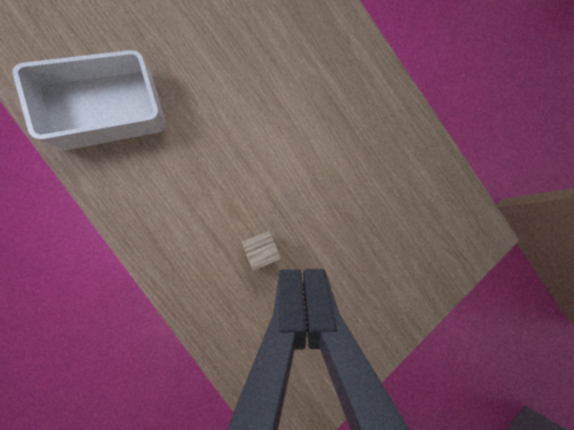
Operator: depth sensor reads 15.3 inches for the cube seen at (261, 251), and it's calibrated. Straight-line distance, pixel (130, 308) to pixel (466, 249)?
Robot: ~53.9 inches
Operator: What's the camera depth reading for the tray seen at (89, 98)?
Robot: ~15.8 inches
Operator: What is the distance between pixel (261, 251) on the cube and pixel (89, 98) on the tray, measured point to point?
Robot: ~15.2 inches
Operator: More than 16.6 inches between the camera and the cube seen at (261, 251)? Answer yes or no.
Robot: no
